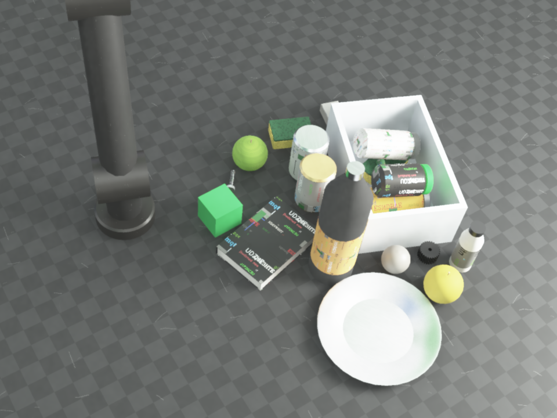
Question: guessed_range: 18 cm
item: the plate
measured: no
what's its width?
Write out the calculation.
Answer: Distance from the camera: about 148.6 cm
Opposite edges: (318, 329), (440, 329)
Size in pixels = 440 - 318 = 122 px
Focal length: about 800 px
Real size = distance from the camera * size in pixels / focal length = 148.6 * 122 / 800 = 22.7 cm
